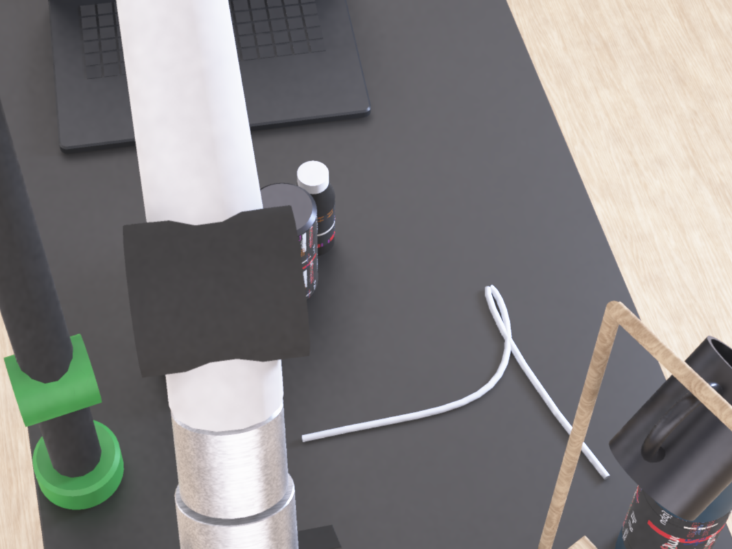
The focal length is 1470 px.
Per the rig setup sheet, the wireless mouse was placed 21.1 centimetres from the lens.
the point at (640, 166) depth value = 274.7 centimetres
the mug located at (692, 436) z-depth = 89.3 centimetres
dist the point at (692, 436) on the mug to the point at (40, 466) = 63.9 centimetres
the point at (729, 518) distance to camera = 234.3 centimetres
